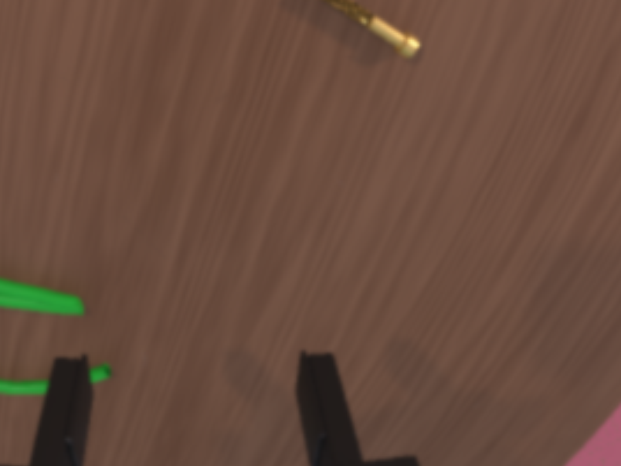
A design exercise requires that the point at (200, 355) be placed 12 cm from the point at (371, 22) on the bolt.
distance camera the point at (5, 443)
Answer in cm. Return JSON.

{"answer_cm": 26}

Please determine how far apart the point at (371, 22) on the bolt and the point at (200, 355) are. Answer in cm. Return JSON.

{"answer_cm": 15}

